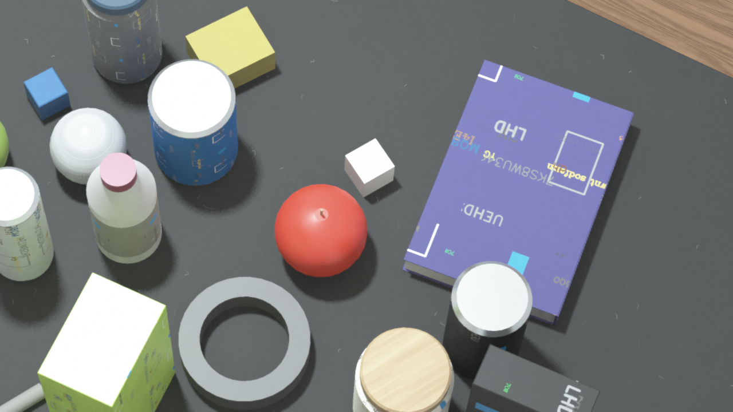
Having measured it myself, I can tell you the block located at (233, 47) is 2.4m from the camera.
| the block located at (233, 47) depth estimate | 2.4m |
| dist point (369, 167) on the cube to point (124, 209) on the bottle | 0.3m |
